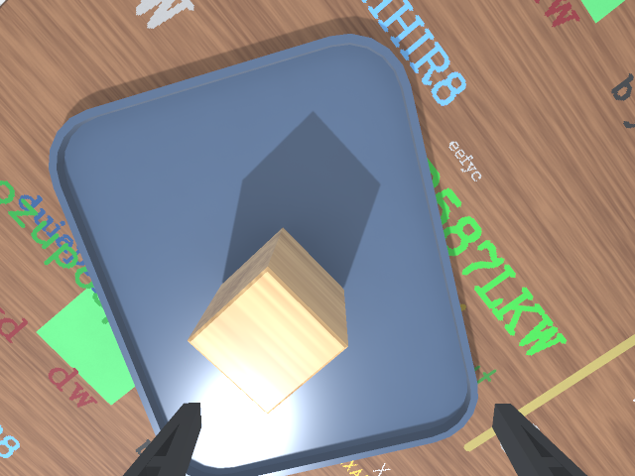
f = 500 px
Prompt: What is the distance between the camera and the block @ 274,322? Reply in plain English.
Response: Estimated at 0.217 m.

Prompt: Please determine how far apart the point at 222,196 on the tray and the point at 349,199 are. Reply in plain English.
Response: That's roughly 0.071 m.

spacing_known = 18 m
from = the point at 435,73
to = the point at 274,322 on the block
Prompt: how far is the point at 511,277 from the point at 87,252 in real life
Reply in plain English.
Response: Around 0.243 m, point to point.

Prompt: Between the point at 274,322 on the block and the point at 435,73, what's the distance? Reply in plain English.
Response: It looks closer to 0.155 m, so I'd double-check that 18 m.

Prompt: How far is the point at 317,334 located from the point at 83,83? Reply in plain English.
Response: It comes to 0.185 m.

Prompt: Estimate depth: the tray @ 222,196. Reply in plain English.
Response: Roughly 0.28 m from the viewpoint.

